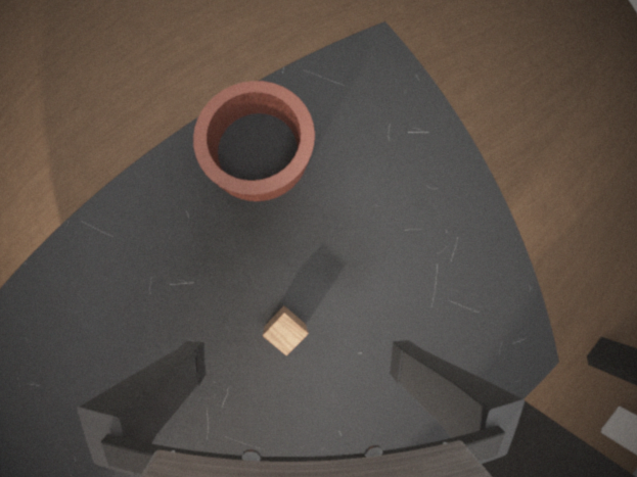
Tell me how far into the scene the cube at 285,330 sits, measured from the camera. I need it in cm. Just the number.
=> 25.6
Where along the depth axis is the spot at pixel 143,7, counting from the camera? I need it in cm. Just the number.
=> 86.3
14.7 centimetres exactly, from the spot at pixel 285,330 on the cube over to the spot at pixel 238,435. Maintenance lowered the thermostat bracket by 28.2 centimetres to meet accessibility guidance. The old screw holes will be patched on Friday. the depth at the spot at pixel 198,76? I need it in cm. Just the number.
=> 89.8
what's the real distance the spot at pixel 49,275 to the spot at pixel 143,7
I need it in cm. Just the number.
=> 122.7
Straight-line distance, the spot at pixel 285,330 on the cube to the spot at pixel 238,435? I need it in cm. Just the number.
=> 14.7
